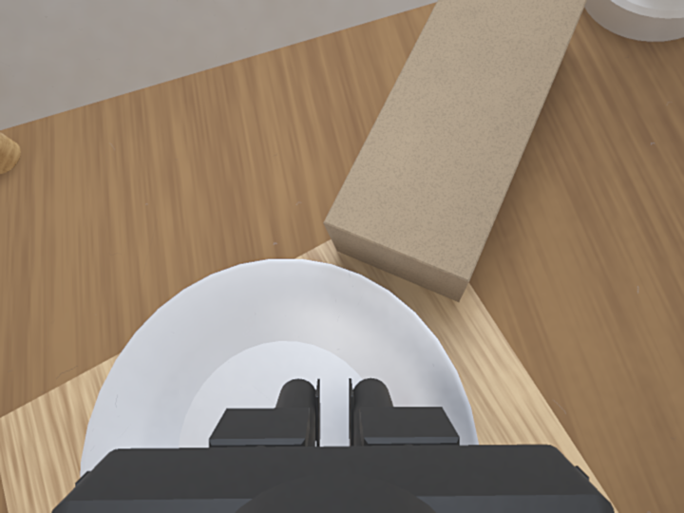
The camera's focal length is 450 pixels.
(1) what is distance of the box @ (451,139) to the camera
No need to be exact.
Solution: 24 cm
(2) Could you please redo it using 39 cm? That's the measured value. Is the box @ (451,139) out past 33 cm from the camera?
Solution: Yes
